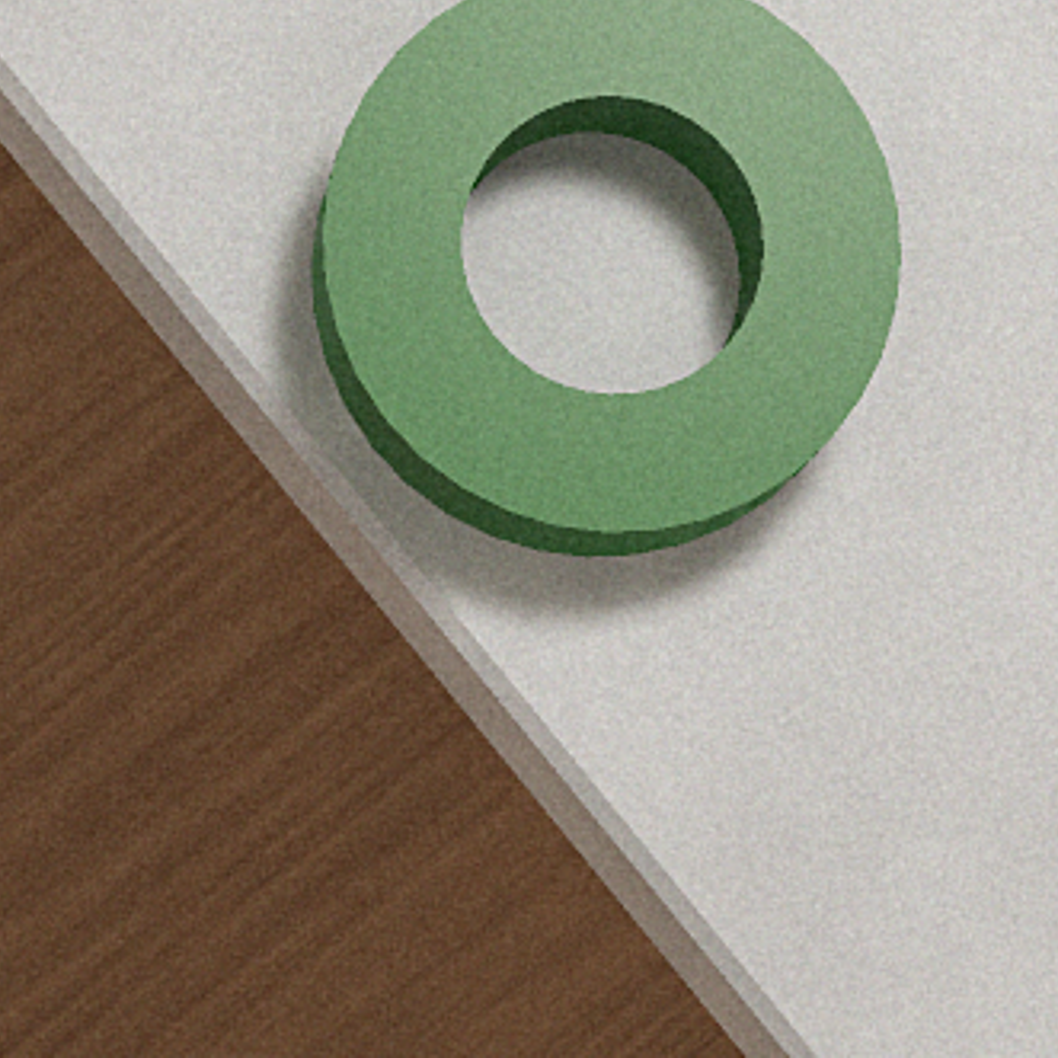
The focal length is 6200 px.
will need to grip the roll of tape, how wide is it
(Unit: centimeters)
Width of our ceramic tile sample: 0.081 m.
6.2
